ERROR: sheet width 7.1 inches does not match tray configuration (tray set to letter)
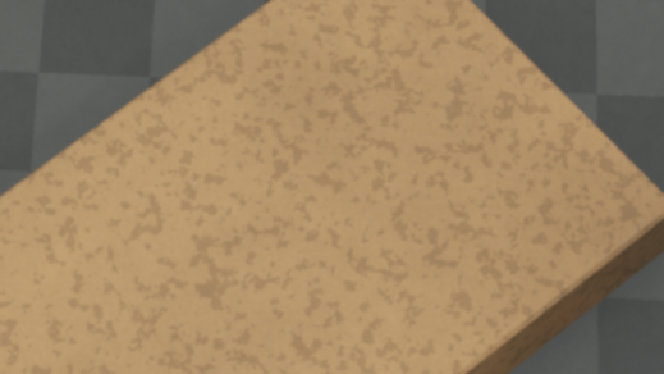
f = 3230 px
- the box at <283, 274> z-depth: 24.3 inches
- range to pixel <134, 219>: 24.4 inches
